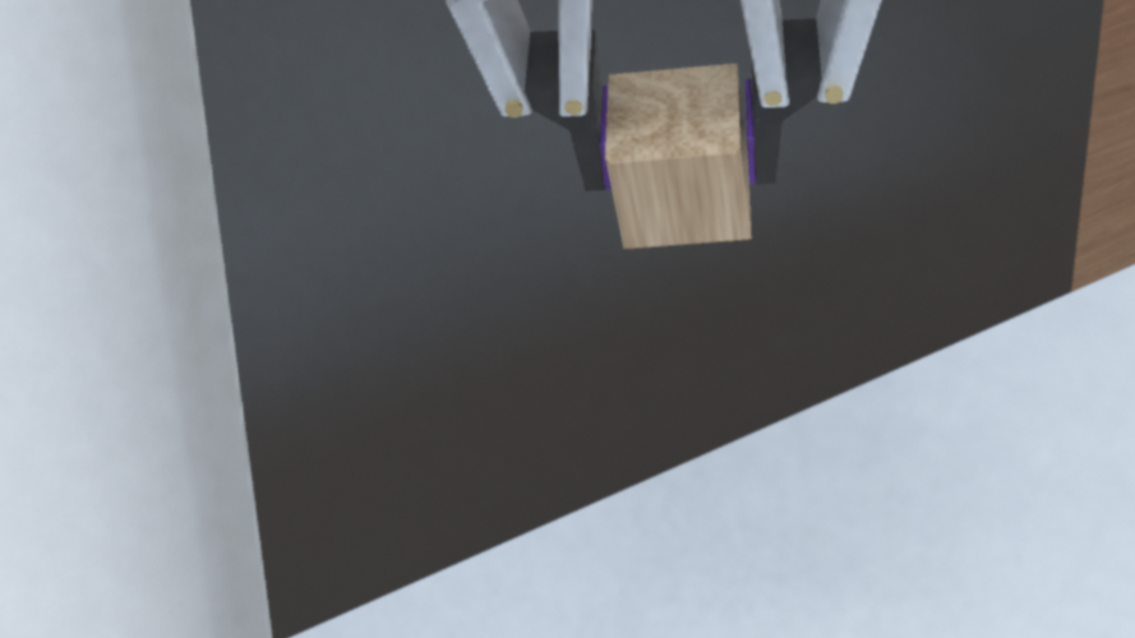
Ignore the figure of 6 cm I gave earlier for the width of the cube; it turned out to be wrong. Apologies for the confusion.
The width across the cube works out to 4 cm.
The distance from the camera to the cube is 41 cm.
